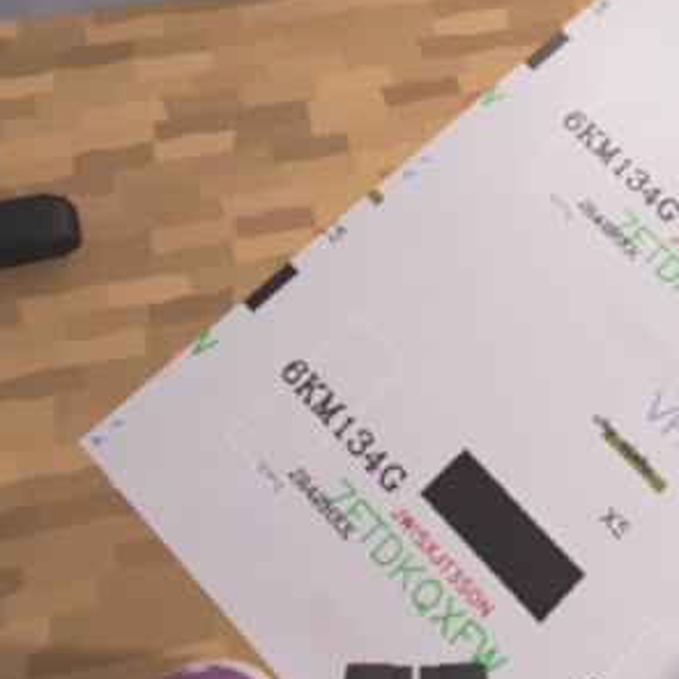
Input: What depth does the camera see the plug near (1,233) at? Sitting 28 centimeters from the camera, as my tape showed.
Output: 28 centimeters
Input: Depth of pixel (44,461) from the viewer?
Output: 28.4 centimeters
